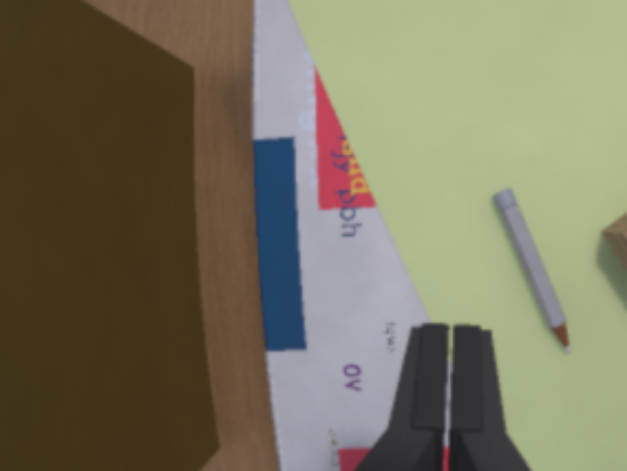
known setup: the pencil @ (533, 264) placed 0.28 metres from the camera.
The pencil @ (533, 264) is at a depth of 0.28 metres.
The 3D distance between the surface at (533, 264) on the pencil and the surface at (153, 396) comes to 0.746 metres.
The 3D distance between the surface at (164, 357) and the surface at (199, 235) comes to 0.259 metres.
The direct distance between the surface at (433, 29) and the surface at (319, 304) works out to 0.158 metres.
